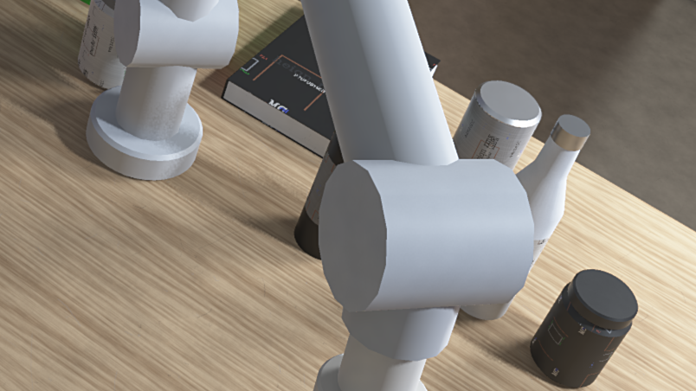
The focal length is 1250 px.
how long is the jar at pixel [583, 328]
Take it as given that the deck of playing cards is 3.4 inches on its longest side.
Approximately 4.5 inches.
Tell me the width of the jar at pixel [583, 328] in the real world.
Approximately 2.6 inches.
